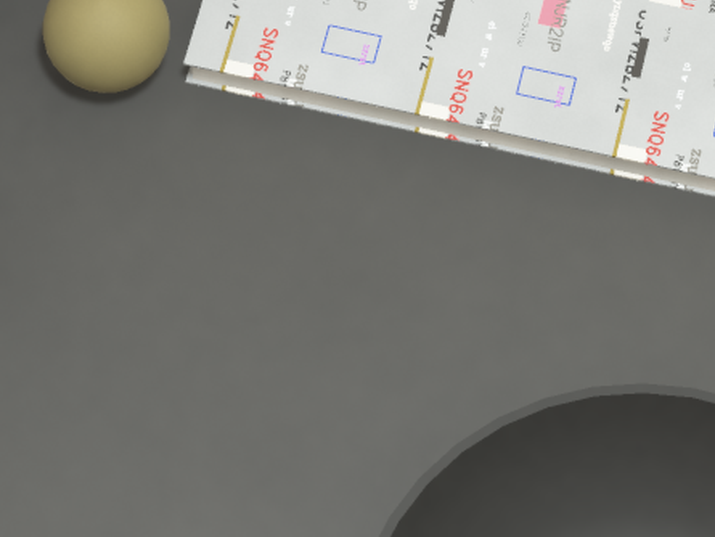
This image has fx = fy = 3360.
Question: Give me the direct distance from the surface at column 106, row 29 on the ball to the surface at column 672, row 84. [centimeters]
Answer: 17.8

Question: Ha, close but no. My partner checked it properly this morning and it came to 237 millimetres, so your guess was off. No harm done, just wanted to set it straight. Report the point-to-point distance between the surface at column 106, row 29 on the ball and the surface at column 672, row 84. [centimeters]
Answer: 23.7

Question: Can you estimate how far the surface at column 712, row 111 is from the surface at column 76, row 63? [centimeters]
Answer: 26.5

